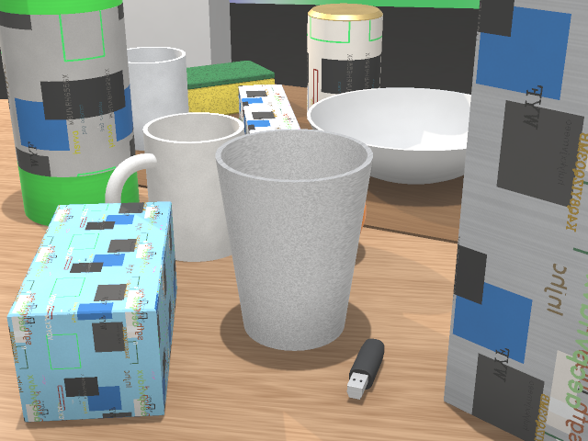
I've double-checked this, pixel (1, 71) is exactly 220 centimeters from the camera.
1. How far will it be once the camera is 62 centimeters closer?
158 centimeters.
